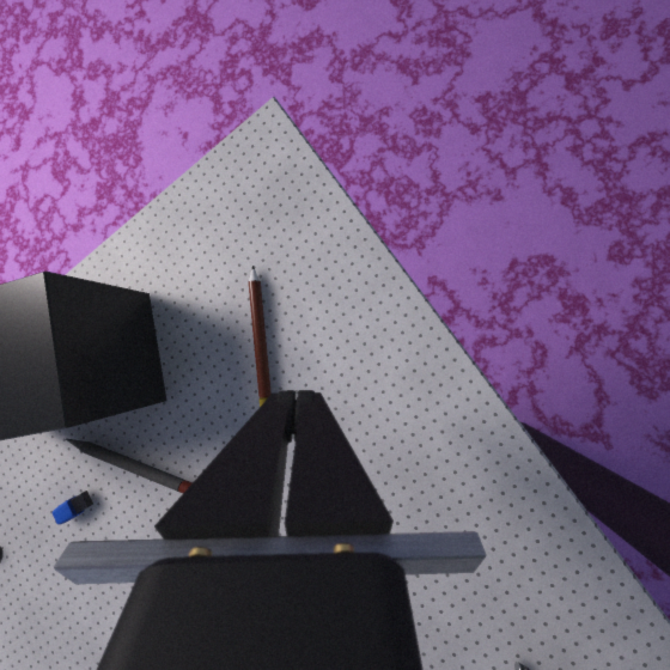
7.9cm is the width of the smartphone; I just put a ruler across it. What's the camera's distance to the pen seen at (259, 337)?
19.8cm
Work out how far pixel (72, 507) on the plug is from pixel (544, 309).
108.4cm
